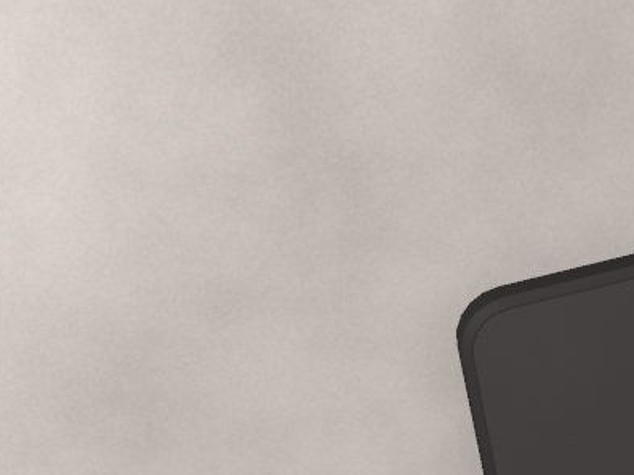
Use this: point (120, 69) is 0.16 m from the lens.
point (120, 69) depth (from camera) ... 0.16 m
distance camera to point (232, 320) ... 0.174 m
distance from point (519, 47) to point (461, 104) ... 0.011 m
